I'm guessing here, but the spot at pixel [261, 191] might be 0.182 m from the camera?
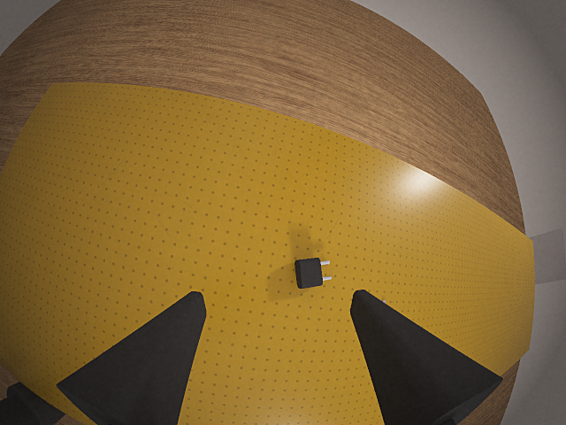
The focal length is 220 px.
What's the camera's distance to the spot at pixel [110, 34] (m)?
1.155 m.
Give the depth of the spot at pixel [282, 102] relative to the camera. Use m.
1.341 m.
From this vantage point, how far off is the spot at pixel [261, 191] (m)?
0.275 m.
